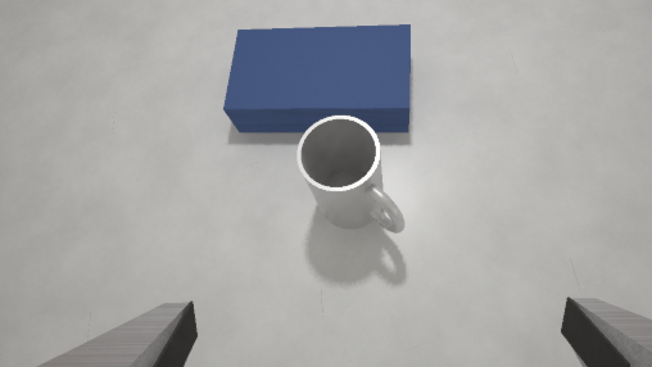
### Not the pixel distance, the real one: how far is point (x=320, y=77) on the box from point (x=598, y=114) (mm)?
282

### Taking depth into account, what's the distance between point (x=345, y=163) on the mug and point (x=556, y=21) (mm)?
290

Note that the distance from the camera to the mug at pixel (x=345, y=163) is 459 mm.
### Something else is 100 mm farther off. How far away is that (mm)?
559

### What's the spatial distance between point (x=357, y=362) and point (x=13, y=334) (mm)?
367

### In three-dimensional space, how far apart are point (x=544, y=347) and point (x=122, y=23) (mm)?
649

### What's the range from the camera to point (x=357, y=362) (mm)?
404

